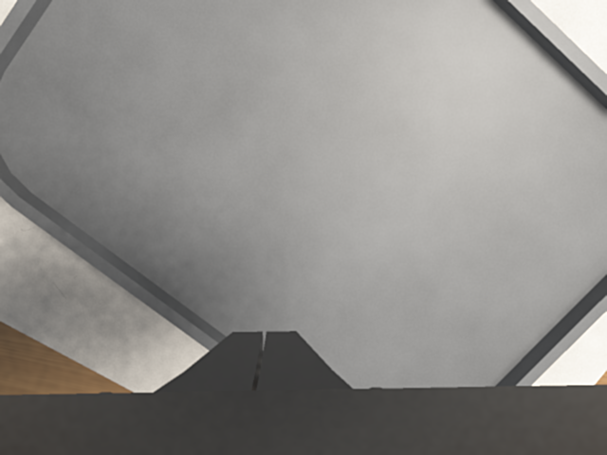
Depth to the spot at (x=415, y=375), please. about 9.9 inches
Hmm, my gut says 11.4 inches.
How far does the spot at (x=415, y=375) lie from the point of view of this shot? about 9.9 inches
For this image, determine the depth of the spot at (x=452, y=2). about 8.4 inches
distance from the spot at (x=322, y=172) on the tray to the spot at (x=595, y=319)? about 5.5 inches
